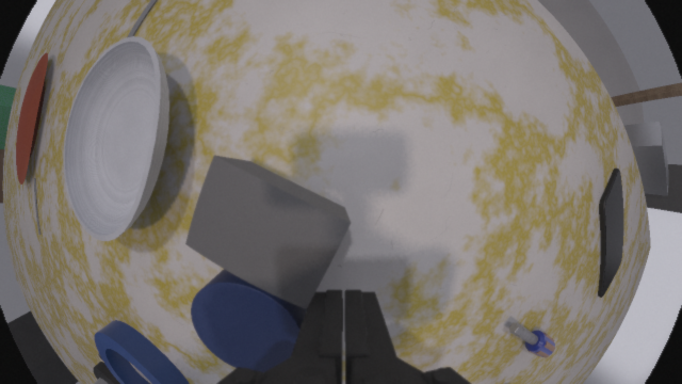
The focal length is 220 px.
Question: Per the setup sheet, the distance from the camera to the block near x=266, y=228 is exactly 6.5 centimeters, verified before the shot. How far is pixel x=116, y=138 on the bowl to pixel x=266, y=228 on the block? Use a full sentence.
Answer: Taking depth into account, pixel x=116, y=138 on the bowl and pixel x=266, y=228 on the block are 12.9 centimeters apart.

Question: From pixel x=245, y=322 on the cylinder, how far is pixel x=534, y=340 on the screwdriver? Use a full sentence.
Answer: A straight line from pixel x=245, y=322 on the cylinder to pixel x=534, y=340 on the screwdriver would be 20 centimeters long.

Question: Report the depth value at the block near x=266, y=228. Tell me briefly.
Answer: The block near x=266, y=228 is at a depth of 6.5 centimeters.

